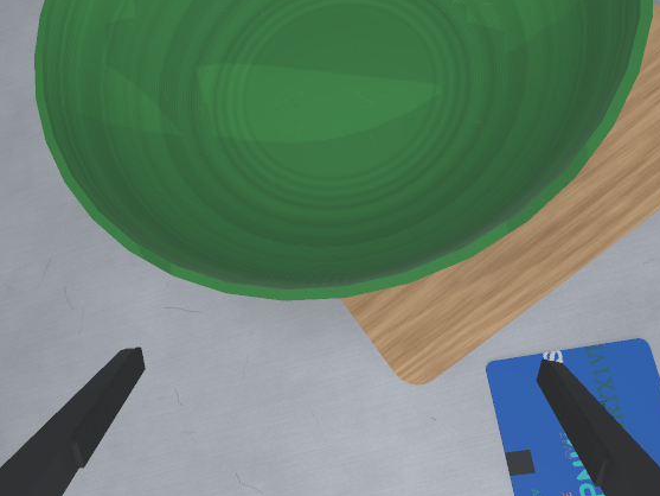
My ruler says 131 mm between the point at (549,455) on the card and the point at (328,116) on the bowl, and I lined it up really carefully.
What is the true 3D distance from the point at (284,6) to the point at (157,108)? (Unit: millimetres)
65 mm
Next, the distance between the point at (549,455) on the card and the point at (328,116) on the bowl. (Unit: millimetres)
131 mm
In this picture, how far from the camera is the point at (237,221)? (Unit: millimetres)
155 mm
